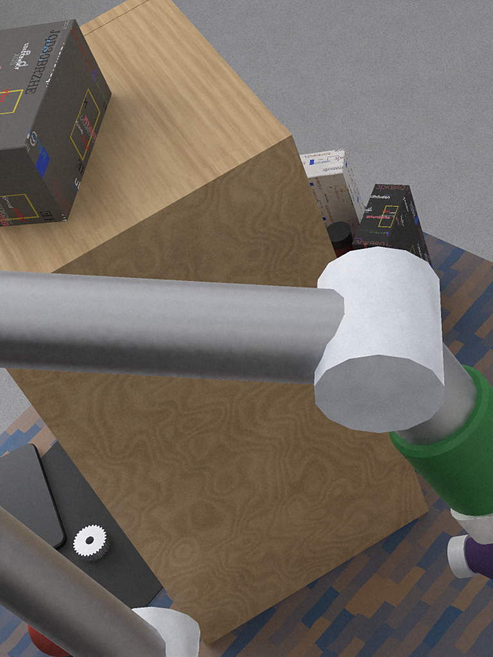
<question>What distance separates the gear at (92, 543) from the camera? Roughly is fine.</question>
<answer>About 1.37 meters</answer>
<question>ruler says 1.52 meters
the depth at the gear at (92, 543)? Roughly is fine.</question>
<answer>1.52 meters</answer>
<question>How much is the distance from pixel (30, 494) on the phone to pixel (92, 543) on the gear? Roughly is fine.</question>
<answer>About 0.13 meters</answer>
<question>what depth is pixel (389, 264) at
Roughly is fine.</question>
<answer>About 0.82 meters</answer>
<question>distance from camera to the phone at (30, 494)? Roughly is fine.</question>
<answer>About 1.6 meters</answer>
